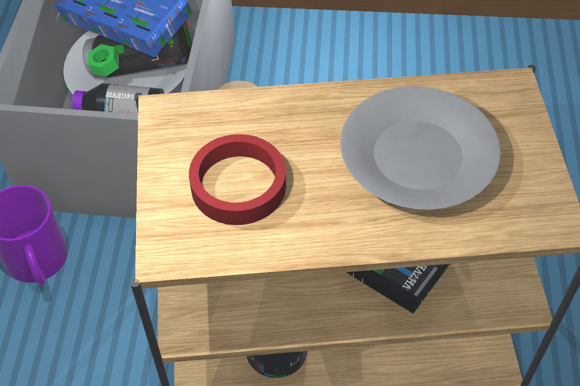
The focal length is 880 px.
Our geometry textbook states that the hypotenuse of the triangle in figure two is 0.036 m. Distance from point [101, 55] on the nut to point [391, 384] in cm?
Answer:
61 centimetres
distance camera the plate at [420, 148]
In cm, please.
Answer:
90.5 centimetres
